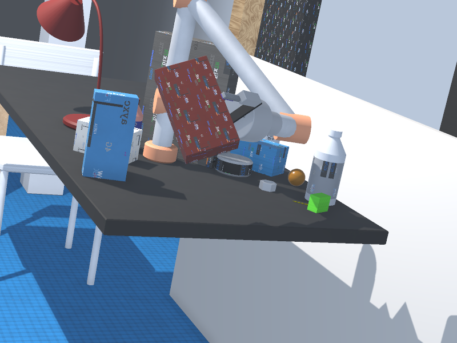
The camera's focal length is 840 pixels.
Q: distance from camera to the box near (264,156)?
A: I'd estimate 1.96 metres.
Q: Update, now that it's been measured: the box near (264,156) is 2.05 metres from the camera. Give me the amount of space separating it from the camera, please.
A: 2.05 metres, going by the figure you gave.
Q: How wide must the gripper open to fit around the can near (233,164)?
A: 0.09 metres
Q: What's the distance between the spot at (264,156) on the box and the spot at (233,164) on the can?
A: Straight line: 0.11 metres.
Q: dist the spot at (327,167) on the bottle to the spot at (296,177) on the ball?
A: 0.14 metres
